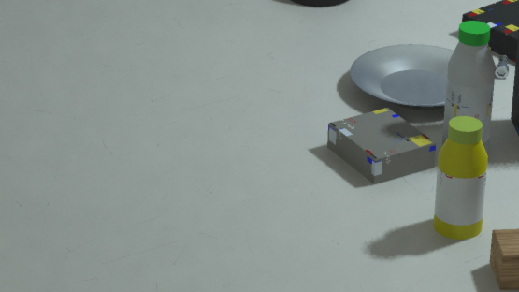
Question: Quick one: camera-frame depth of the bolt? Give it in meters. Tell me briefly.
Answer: That's 1.99 metres.

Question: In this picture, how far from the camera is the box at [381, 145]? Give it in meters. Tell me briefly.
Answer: Around 1.79 metres.

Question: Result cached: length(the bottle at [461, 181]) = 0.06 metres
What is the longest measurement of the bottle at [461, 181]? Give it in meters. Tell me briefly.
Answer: 0.06 metres.

